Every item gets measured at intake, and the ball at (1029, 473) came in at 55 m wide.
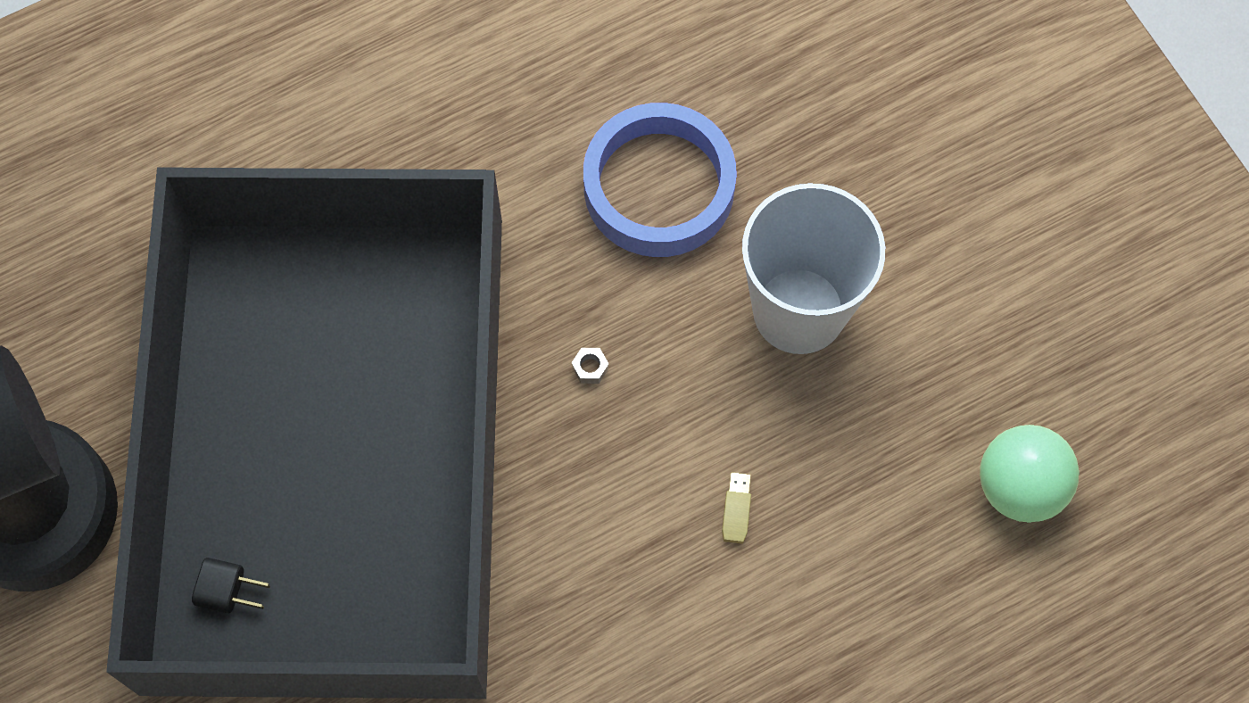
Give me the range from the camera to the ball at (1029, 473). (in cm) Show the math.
55 m can't be right, so I'll go by the picture.
Physical size ≈ 5.5 cm
Opposite edges: (980, 473), (1078, 473)
Apparent size = 1078 - 980 = 98 px
Focal length ≈ 1920 px
Depth = focal length × physical size / apparent size = 1920 × 5.5 / 98 = 107.8 cm
